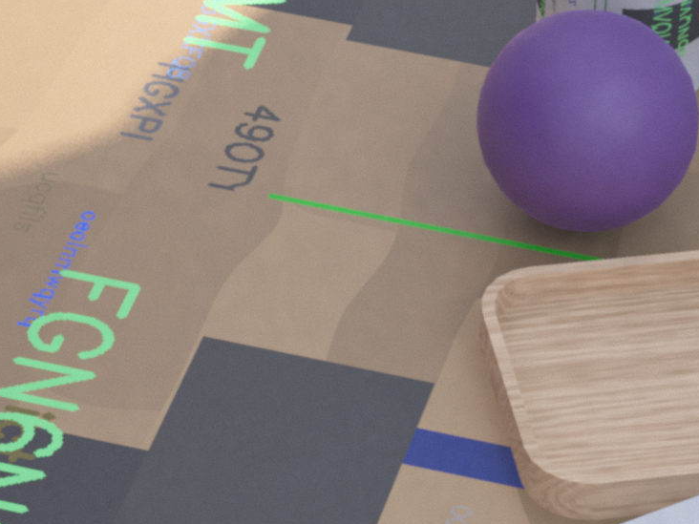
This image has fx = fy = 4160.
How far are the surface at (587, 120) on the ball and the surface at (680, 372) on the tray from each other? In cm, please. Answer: approx. 6.7 cm
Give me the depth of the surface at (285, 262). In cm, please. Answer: approx. 105.9 cm
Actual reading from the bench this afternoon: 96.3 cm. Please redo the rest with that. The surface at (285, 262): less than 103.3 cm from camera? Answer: yes
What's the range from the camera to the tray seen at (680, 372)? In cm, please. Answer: approx. 93.2 cm
